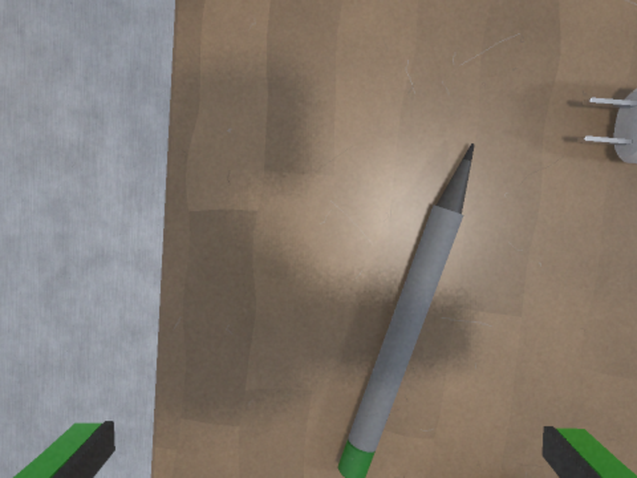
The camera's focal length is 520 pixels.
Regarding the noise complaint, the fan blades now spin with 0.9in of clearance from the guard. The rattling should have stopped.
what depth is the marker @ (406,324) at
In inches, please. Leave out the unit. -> 7.5
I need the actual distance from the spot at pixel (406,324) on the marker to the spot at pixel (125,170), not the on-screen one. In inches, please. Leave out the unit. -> 33.1
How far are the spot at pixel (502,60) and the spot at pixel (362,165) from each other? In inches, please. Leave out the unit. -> 2.5
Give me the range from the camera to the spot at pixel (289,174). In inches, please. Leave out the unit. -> 7.8
